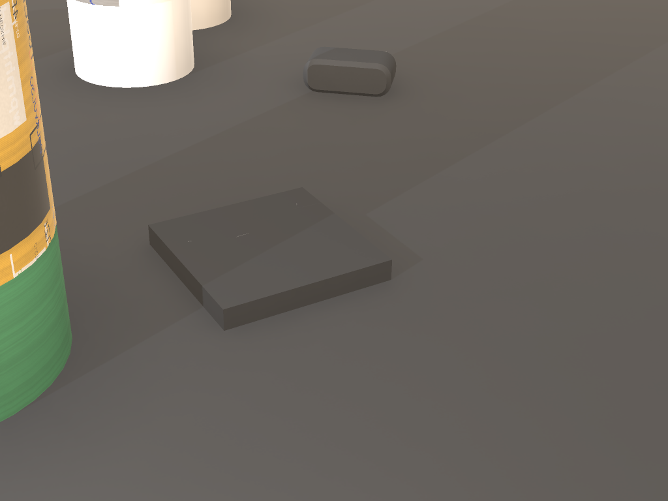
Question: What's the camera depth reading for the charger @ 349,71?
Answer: about 47.9 centimeters

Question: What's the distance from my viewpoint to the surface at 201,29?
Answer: about 57 centimeters

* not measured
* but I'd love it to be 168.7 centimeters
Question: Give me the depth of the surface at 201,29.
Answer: about 57 centimeters

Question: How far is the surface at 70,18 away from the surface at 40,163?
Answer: about 24.5 centimeters

